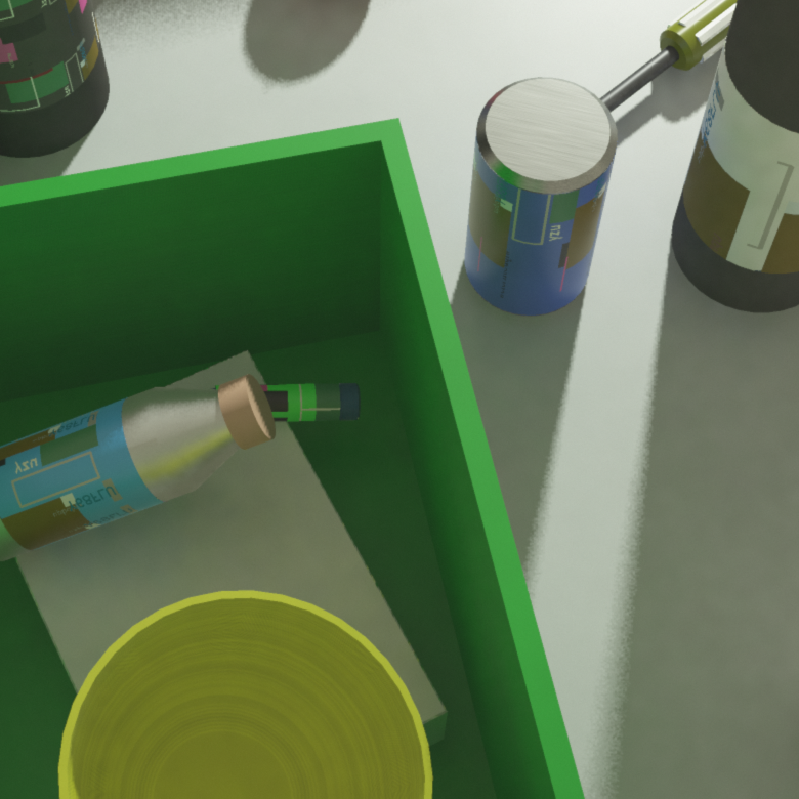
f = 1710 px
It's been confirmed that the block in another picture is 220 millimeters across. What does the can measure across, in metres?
0.064 m

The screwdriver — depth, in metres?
0.939 m

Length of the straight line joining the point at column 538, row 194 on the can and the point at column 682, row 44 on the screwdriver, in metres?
0.207 m

